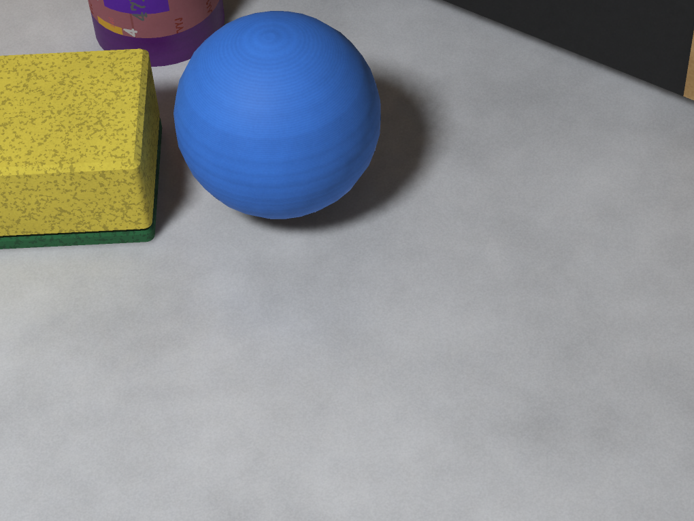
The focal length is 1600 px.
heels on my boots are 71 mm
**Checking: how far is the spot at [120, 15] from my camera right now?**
Around 618 mm.

